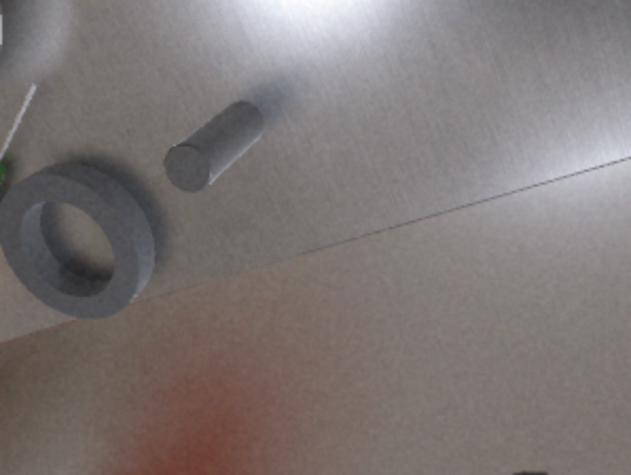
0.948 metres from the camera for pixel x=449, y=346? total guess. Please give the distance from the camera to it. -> ~1.393 metres
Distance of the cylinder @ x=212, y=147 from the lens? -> ~0.349 metres
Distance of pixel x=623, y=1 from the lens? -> ~0.339 metres
